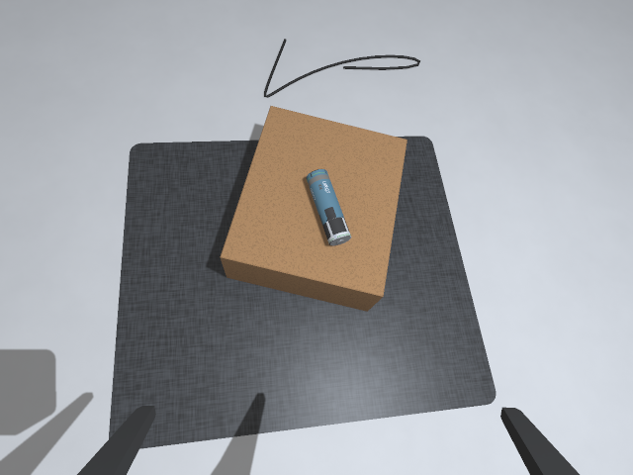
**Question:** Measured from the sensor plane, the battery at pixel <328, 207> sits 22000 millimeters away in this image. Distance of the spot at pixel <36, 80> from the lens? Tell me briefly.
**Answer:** Estimated at 477 millimeters.

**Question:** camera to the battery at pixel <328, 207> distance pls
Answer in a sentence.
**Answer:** Roughly 359 millimeters. The 22000 millimeters figure must have the wrong number or unit.

